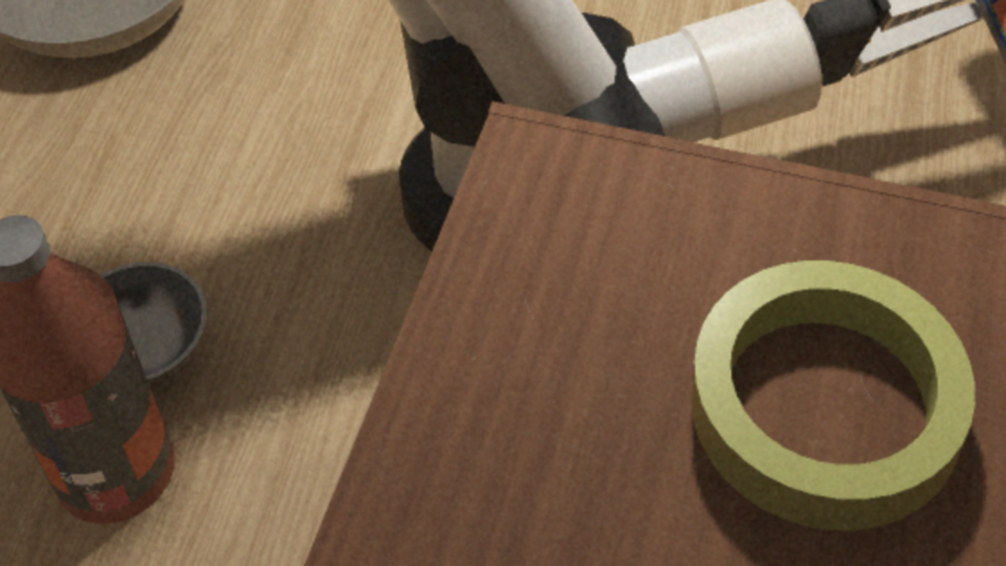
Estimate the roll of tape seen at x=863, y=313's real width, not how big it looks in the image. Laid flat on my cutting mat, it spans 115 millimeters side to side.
115 millimeters
